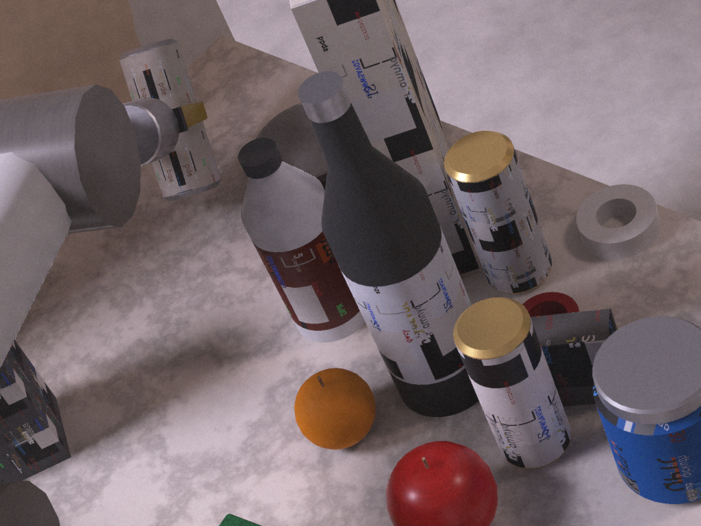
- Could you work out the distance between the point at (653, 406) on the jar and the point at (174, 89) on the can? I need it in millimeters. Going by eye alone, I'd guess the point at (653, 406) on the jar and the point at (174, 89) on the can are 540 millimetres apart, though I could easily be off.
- ~556 millimetres
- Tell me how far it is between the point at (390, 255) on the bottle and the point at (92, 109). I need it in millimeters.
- ~231 millimetres
